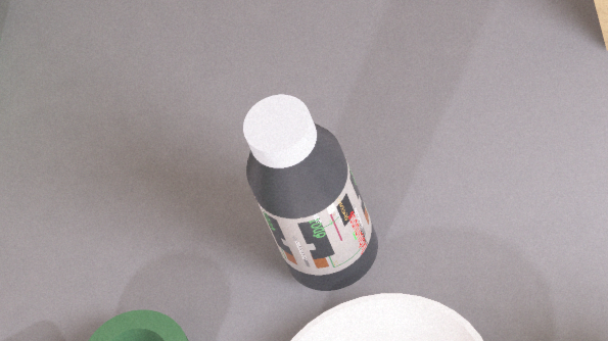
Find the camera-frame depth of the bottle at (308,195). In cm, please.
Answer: 128 cm.
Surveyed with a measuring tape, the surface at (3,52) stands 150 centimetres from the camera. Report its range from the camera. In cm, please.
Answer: 150 cm.
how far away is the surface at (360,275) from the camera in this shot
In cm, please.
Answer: 137 cm.
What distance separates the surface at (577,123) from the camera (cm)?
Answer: 140 cm.
